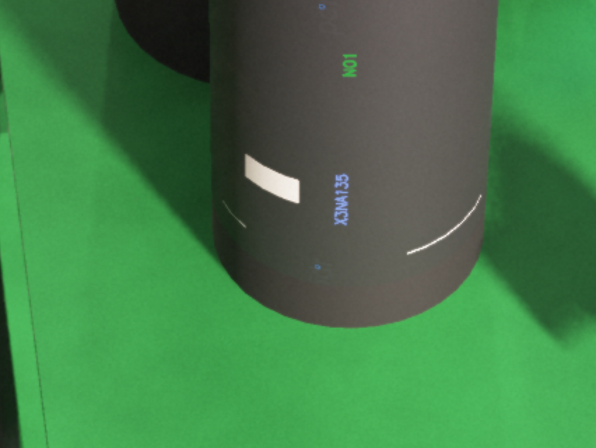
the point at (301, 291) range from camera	96.9cm.
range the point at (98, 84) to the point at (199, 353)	9.7cm.
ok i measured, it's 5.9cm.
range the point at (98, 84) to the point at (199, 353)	5.9cm.
